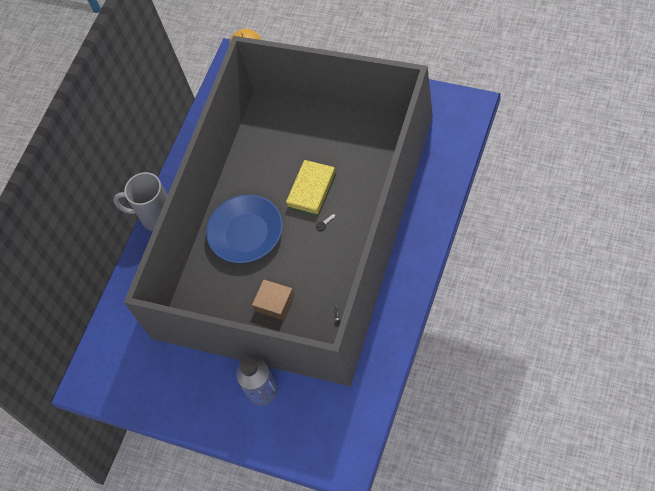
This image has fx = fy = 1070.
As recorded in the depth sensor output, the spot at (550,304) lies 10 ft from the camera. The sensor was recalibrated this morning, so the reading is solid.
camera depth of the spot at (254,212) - 8 ft
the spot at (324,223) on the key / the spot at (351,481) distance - 2 ft
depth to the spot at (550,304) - 10 ft
